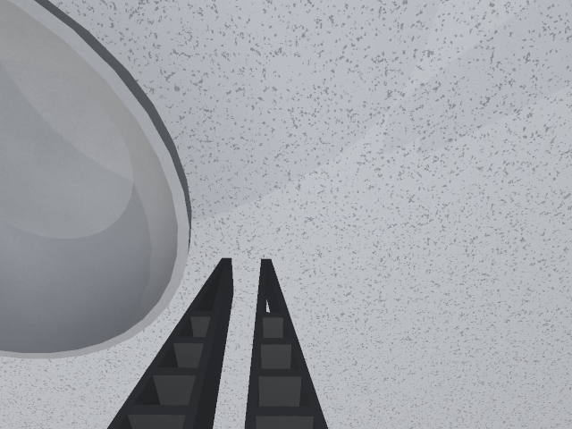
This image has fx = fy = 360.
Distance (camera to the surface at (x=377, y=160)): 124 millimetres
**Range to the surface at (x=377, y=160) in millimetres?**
124 millimetres

